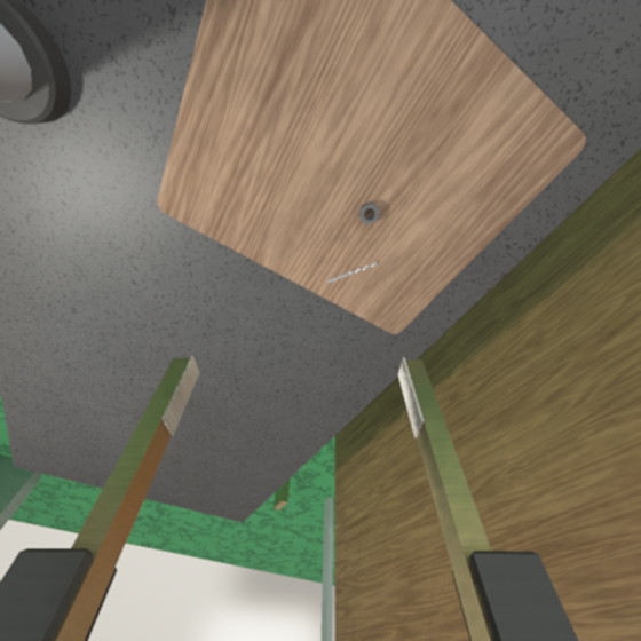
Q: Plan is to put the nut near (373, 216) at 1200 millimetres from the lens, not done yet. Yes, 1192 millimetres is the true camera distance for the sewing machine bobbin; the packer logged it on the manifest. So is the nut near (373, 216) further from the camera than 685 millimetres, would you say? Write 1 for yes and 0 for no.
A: 0
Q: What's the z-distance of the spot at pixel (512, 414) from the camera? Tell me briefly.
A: In camera coordinates, the spot at pixel (512, 414) has a depth of 613 millimetres.
